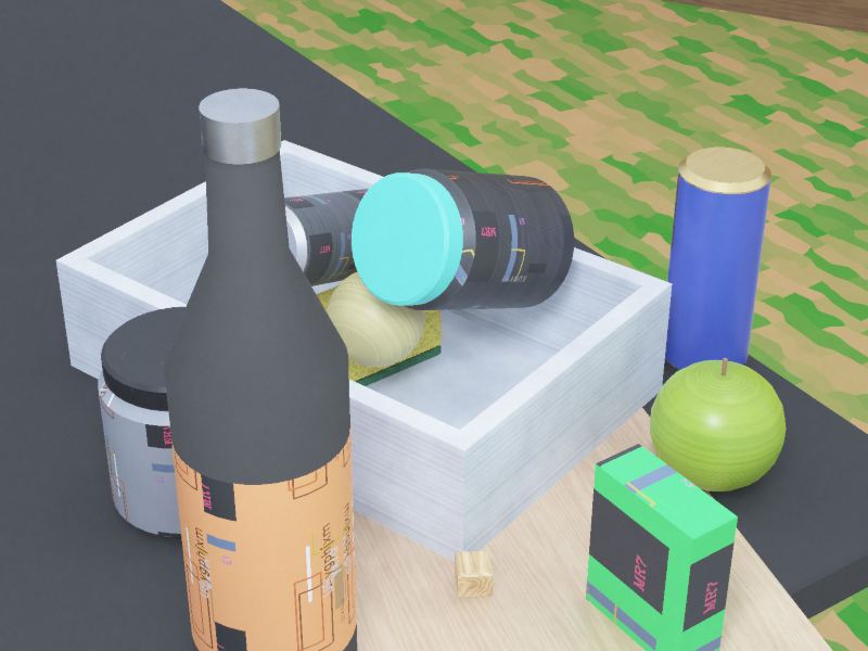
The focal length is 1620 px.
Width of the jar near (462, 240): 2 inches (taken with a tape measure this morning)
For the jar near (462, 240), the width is 2 inches.
